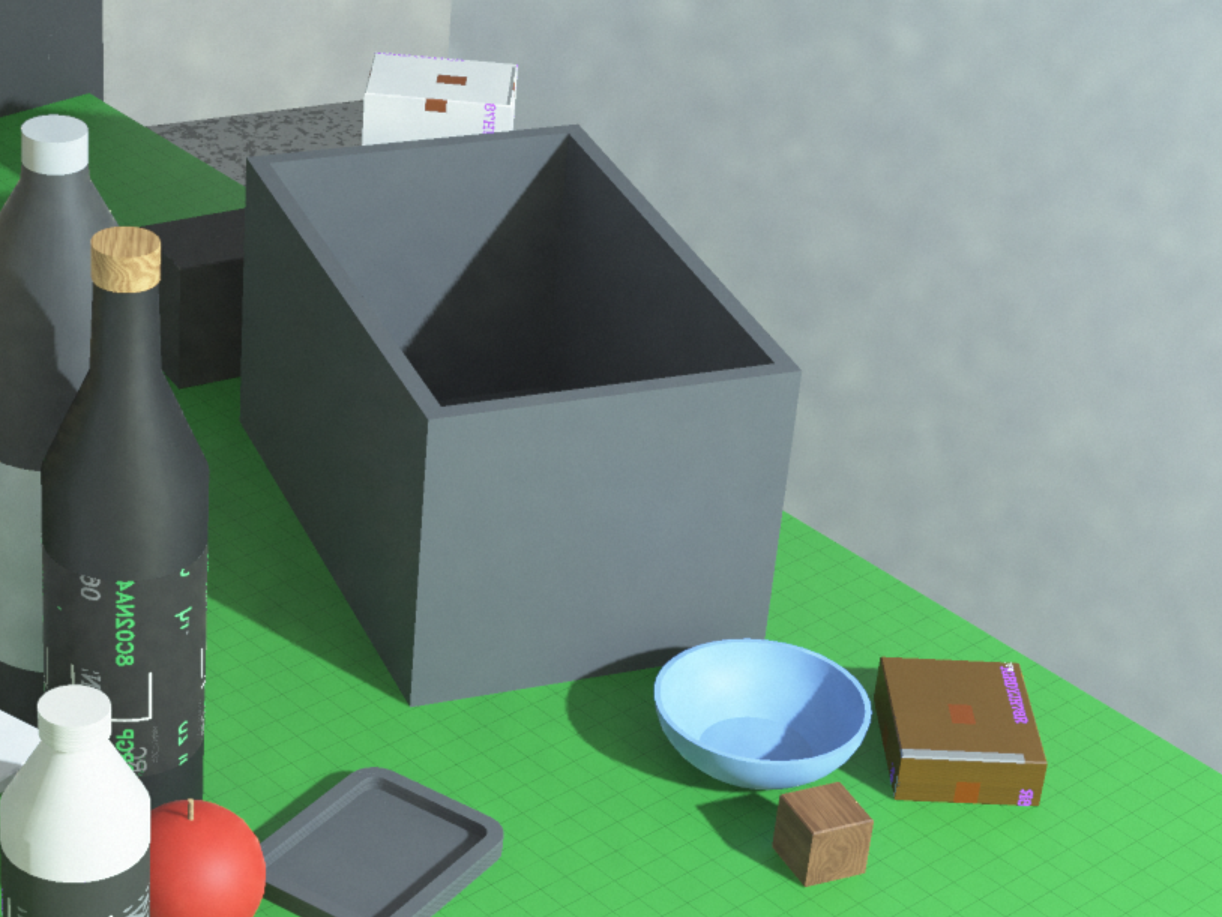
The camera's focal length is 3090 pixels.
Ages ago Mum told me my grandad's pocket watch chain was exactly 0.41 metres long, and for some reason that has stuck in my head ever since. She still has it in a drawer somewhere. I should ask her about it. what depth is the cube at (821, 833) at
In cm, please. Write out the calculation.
Actual size: about 5.1 cm
Edges: (772, 845), (873, 823)
Apparent size = sqrt((873 - 772)^2 + (845 - 823)^2) = 103 px
Distance = focal length * actual size / apparent size = 3090 * 5.1 / 103 = 153.0 cm
